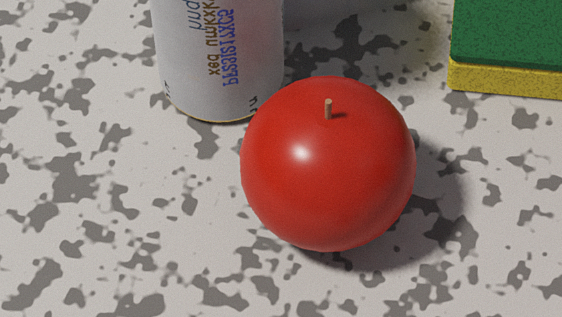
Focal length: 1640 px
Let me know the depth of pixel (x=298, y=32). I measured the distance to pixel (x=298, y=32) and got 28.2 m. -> I think there's been a mix-up: it looks like 28.2 inches, not 28.2 m.
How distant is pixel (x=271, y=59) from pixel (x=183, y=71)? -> 1.4 inches
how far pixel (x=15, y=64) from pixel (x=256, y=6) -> 5.2 inches
